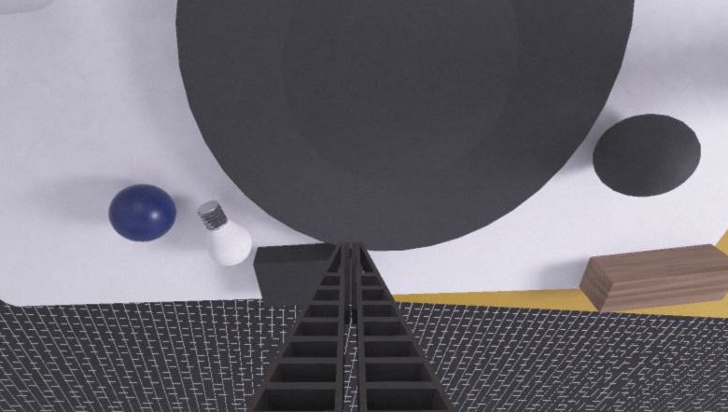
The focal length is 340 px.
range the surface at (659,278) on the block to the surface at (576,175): 12.7 cm
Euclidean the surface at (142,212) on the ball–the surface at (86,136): 6.9 cm
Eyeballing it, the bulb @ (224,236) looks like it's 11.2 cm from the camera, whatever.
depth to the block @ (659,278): 31 cm
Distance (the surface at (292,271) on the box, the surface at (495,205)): 17.2 cm
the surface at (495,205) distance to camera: 27.1 cm
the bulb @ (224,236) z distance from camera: 25.7 cm
